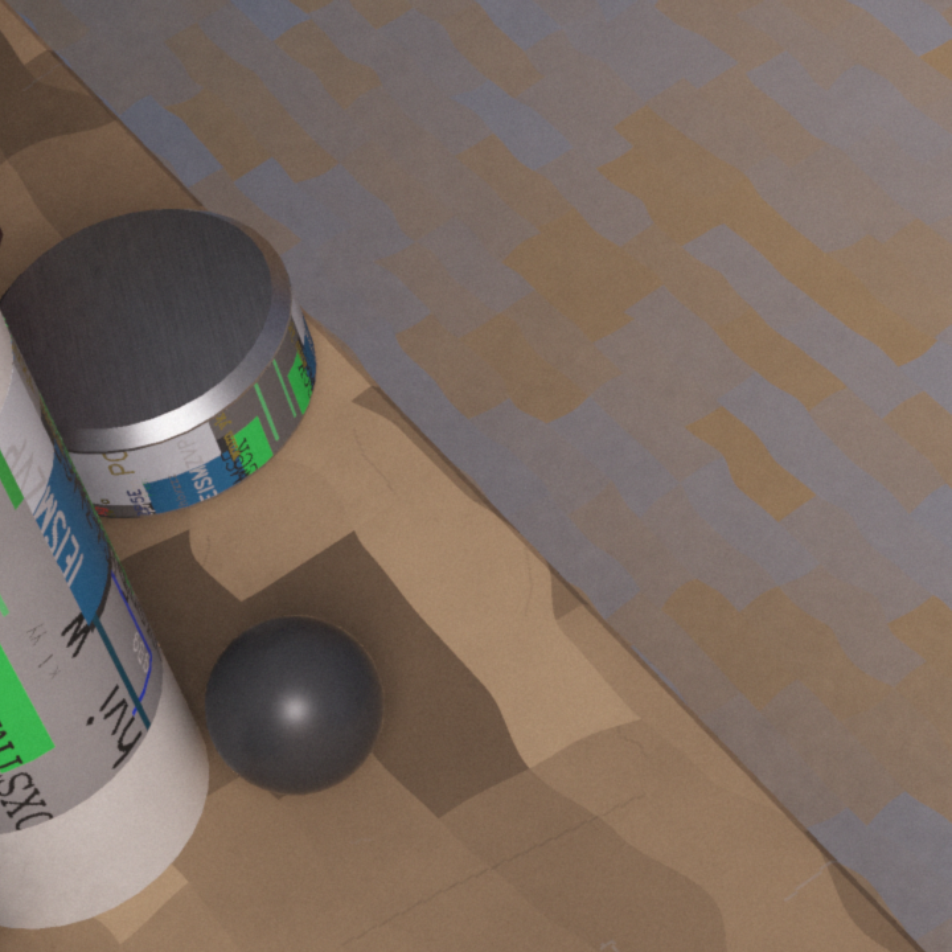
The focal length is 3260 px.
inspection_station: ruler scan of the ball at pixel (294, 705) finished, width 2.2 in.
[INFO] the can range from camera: 44 in
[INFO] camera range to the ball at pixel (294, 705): 39.6 in
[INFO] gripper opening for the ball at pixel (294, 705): 2.2 in
